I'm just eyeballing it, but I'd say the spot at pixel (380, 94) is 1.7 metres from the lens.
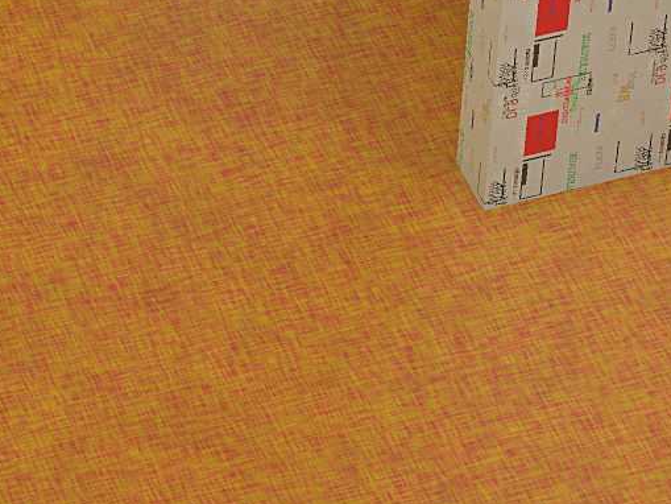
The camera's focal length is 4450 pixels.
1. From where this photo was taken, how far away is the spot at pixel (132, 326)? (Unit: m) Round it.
4.3 metres
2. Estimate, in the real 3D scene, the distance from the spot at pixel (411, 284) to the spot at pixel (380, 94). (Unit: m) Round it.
0.3 metres
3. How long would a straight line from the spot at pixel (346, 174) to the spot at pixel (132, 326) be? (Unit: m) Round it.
0.3 metres
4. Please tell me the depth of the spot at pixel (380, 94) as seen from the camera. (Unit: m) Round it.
4.5 metres
